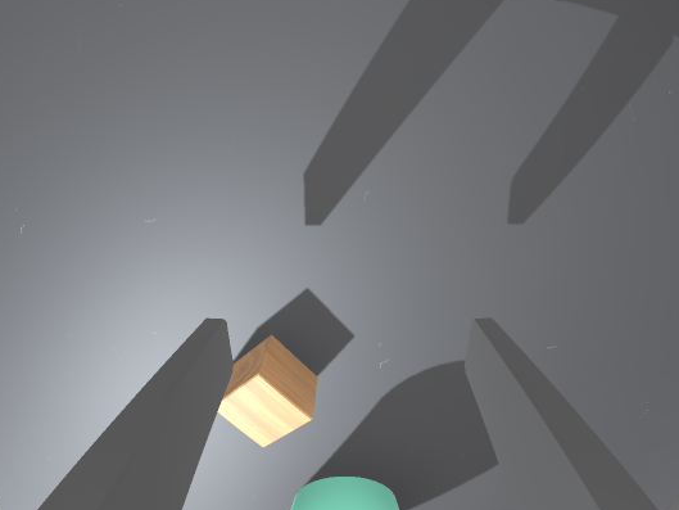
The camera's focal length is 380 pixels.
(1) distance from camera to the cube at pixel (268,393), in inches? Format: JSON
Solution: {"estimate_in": 4.8}
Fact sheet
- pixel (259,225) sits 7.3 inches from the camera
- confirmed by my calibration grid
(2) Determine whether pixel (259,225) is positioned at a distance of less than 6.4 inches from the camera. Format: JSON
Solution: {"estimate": false}
